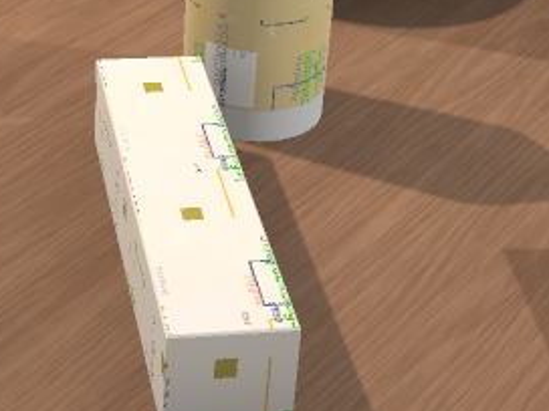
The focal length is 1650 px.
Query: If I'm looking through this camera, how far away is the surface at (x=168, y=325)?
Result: 527mm.
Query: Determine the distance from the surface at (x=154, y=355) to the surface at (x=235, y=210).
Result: 66mm.
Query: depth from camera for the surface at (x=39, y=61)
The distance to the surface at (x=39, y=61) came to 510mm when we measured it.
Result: 510mm.
